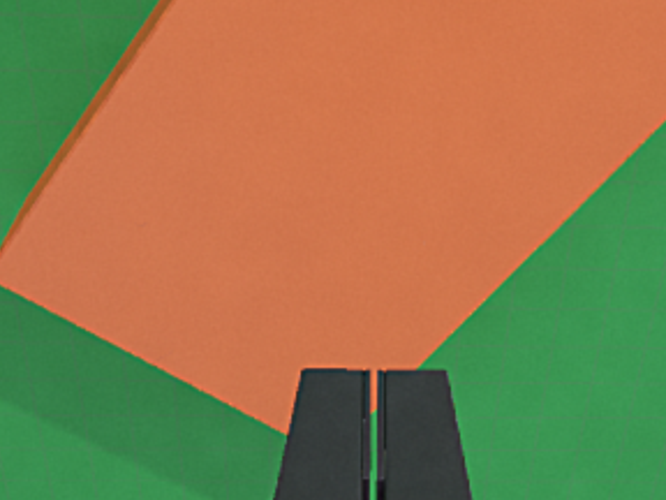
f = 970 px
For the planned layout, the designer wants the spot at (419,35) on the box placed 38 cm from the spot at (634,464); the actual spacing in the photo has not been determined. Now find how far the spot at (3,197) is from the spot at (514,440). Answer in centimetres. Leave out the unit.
17.9

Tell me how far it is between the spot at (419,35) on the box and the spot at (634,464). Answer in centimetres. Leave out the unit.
19.2

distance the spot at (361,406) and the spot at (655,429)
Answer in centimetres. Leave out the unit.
22.5

